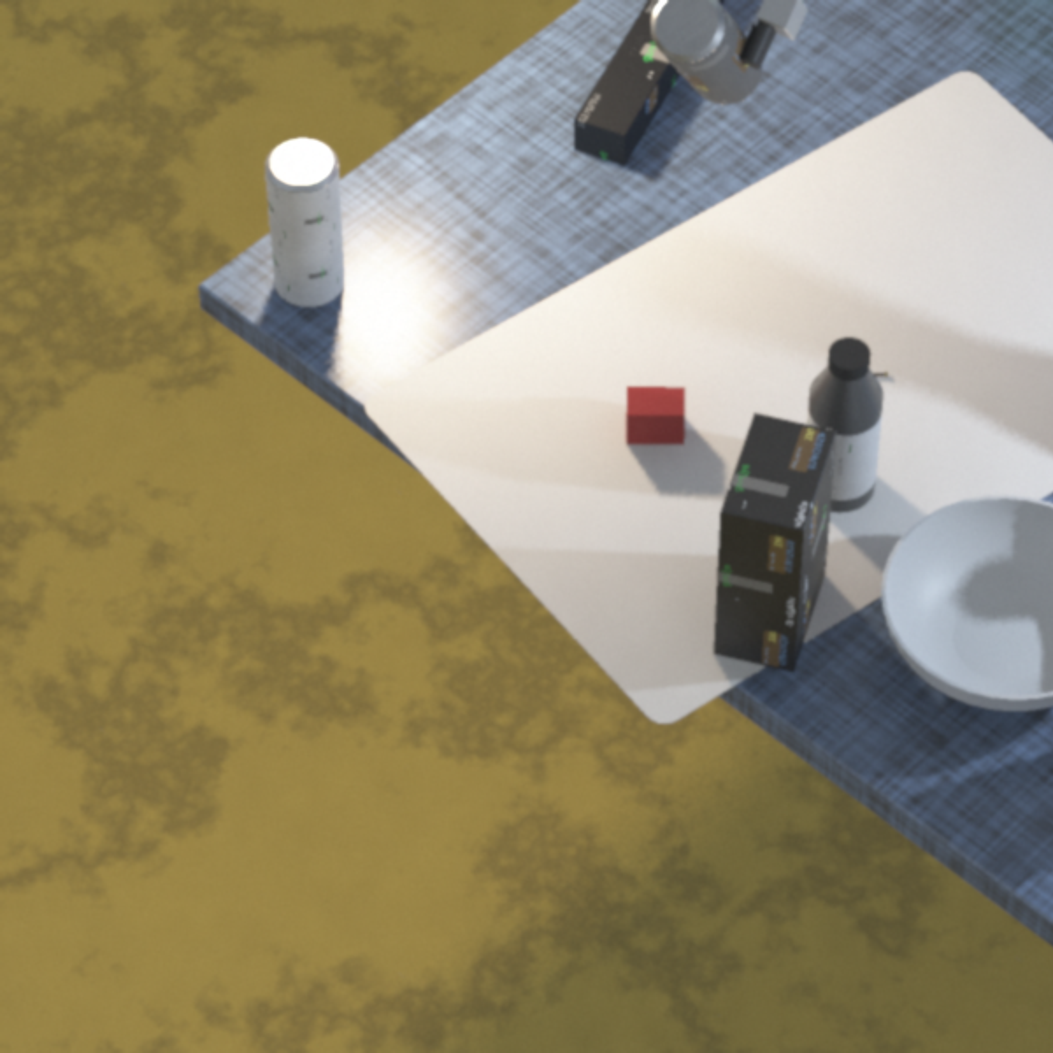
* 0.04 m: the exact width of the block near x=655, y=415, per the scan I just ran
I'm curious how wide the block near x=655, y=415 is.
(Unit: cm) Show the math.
Real size ≈ 4.0 cm, as given
There's nothing to calculate: the width is 4.0 cm.
